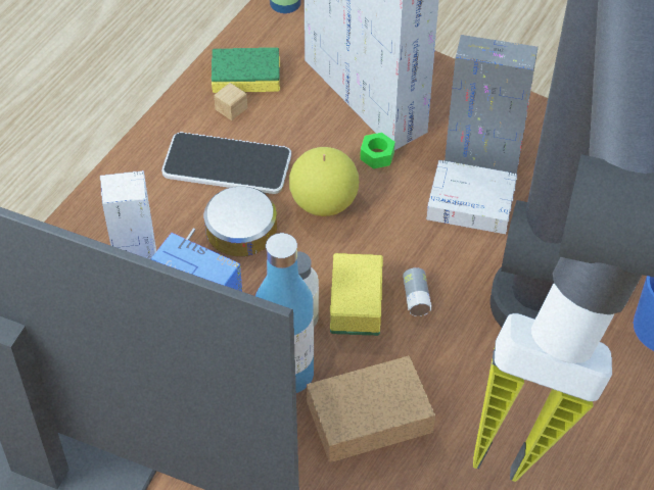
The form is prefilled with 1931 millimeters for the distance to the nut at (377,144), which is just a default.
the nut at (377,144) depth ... 1744 millimeters
